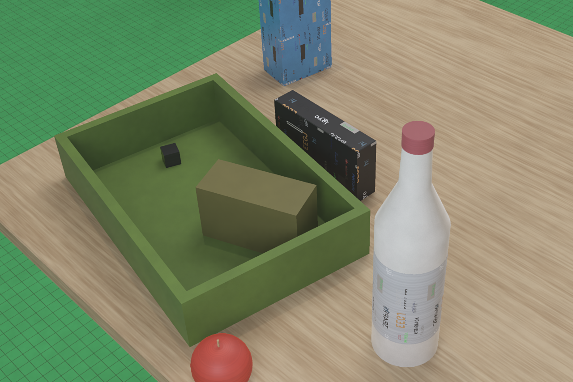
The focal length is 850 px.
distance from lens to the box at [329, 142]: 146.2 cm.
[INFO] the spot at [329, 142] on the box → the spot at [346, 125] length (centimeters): 4.2
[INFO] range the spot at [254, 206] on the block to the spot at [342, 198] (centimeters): 14.1
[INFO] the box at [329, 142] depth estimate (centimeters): 146.2
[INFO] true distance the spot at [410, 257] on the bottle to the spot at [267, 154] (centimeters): 53.3
